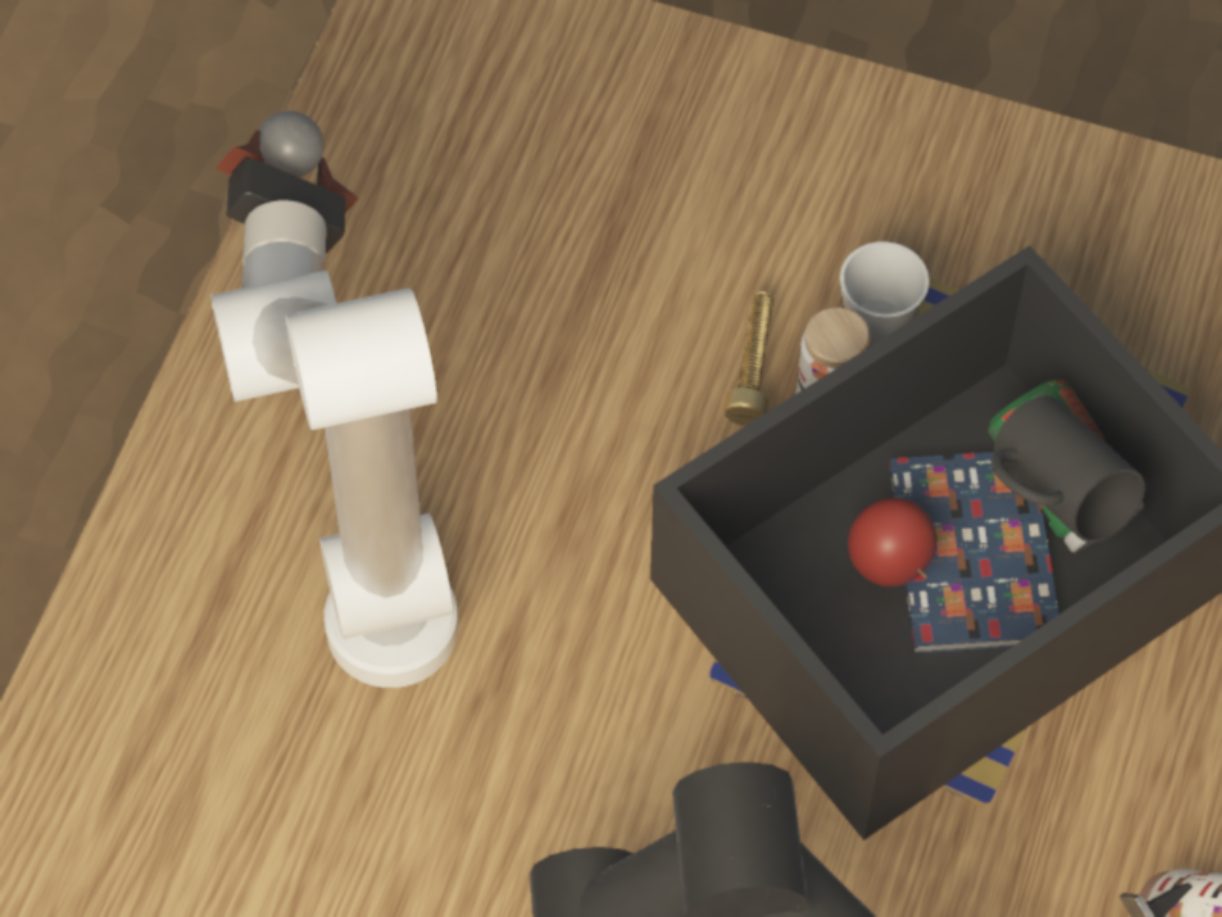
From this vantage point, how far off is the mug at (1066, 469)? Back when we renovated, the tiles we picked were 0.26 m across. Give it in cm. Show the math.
Physical size: about 13.1 cm
Edges: (1005, 419), (1123, 525)
Size in pixels = sqrt((1123 - 1005)^2 + (525 - 419)^2) = 159 px
Focal length: about 3220 px
Depth = focal length * physical size / size in pixels = 3220 * 13.1 / 159 = 265.3 cm
